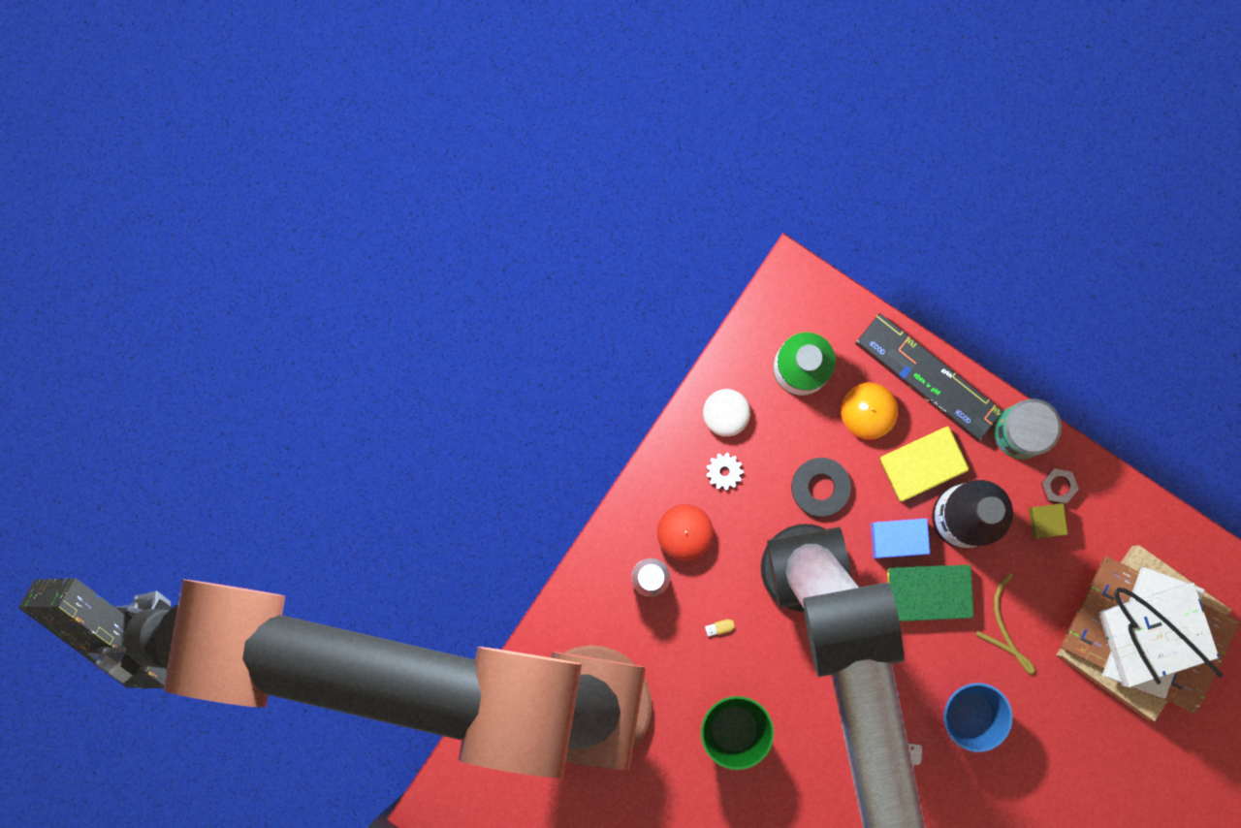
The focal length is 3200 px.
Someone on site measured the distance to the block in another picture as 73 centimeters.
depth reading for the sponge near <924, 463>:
385 centimeters.
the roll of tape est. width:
7 centimeters.
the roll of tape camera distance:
386 centimeters.
